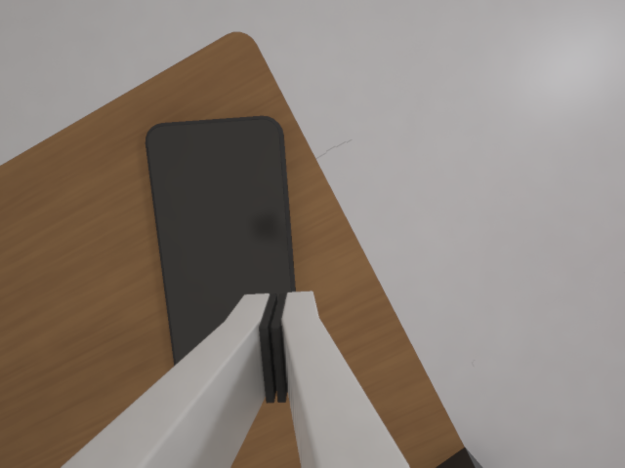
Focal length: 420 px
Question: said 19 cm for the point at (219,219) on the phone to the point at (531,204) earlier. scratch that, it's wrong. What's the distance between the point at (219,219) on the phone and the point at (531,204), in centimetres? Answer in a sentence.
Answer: A string stretched from the point at (219,219) on the phone to the point at (531,204) would measure 16.2 cm.

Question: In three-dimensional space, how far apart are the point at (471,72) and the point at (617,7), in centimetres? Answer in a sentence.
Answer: The direct distance between the point at (471,72) and the point at (617,7) works out to 7.4 cm.

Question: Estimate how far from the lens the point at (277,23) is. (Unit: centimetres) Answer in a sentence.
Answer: The range from the camera to the point at (277,23) is 20.7 cm.

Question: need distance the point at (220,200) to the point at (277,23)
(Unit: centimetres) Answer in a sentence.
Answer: Taking depth into account, the point at (220,200) and the point at (277,23) are 9.2 cm apart.

